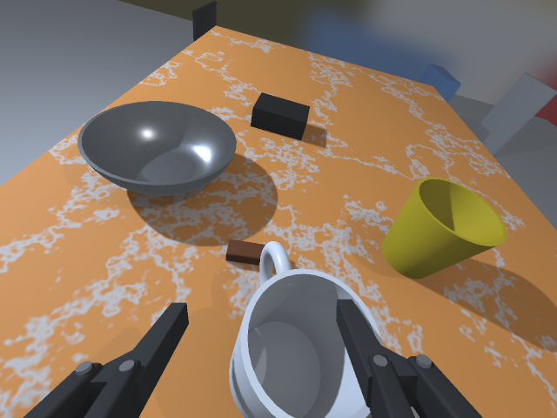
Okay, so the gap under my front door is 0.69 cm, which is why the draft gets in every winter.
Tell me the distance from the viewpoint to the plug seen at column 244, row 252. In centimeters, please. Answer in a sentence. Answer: Measured from the camera, the plug seen at column 244, row 252 is 21.2 cm away.
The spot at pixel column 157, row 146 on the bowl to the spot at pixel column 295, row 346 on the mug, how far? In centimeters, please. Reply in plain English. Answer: Straight-line distance, the spot at pixel column 157, row 146 on the bowl to the spot at pixel column 295, row 346 on the mug: 26 cm.
